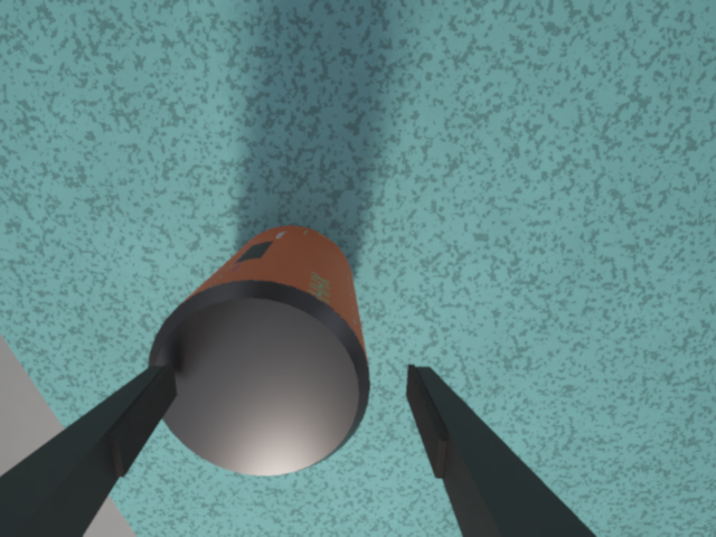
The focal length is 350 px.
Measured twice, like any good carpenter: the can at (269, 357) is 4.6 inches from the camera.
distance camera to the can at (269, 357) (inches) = 4.6
